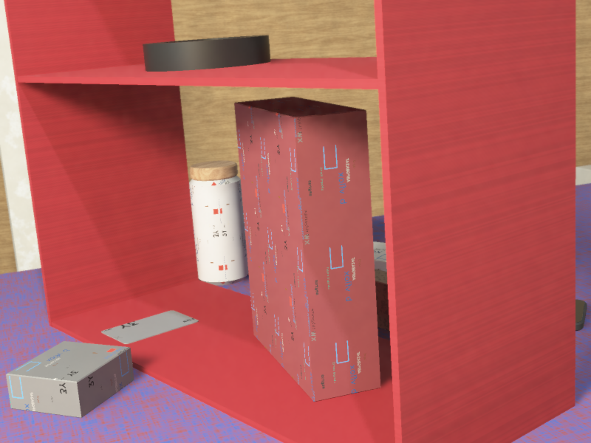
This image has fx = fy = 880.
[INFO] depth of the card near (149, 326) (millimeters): 901
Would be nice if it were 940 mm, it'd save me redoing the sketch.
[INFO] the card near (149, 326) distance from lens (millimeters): 901
